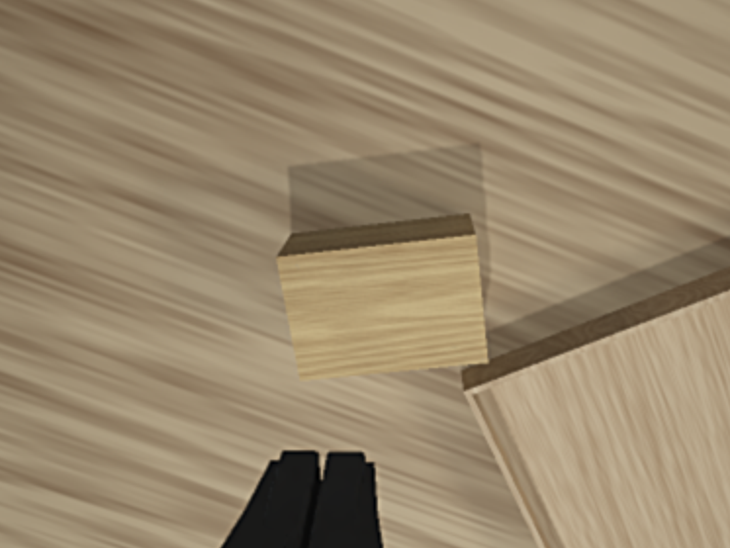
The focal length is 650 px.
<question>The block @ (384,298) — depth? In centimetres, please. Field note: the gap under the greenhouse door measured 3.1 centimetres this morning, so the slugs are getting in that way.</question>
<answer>Roughly 20 centimetres.</answer>
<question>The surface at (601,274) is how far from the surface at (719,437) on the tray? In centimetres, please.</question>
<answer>Around 7.8 centimetres.</answer>
